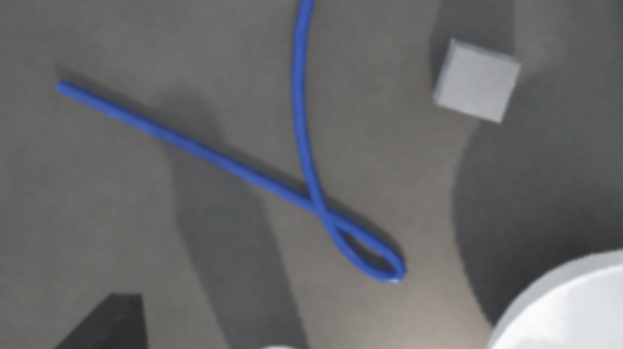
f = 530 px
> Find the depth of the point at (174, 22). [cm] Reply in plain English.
The camera is separated from the point at (174, 22) by 28.3 cm.
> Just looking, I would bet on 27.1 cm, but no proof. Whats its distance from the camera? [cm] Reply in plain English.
The z-distance from the camera to the point at (174, 22) is 28.3 cm.
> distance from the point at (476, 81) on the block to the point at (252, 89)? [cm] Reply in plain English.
Straight-line distance, the point at (476, 81) on the block to the point at (252, 89): 11.8 cm.
